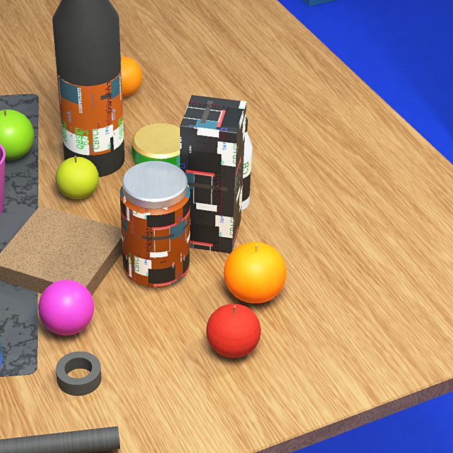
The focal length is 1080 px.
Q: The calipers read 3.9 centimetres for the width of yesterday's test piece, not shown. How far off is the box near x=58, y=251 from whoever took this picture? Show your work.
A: Physical size ≈ 13.5 cm
Opposite edges: (11, 240), (110, 269)
Size in the image = √((110 - 11)² + (269 - 240)²) = 103 px
Depth = focal length × physical size / size in the image = 1080 × 13.5 / 103 = 141.6 cm
